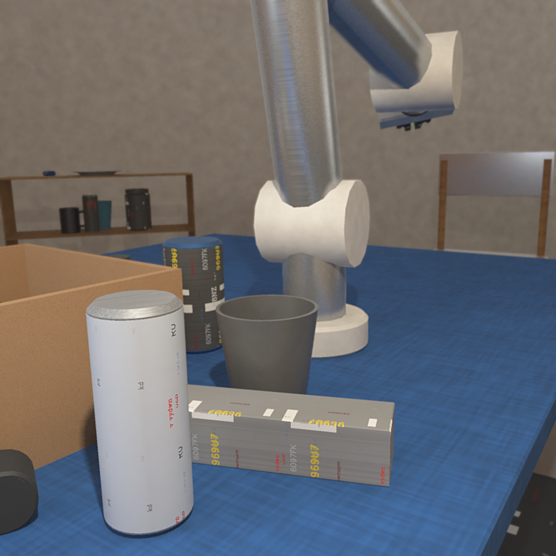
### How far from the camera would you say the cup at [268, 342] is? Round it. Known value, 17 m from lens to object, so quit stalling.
I think there's been a mix-up: it looks like 17 inches, not 17 m.

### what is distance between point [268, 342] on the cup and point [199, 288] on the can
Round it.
8 inches

